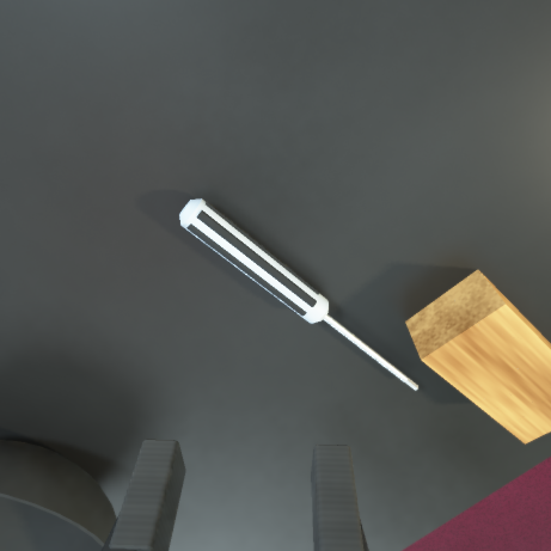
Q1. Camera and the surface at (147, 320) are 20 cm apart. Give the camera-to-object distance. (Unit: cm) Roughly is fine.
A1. 20 cm

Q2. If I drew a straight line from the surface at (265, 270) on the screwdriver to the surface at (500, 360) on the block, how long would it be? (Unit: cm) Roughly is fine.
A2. 11 cm

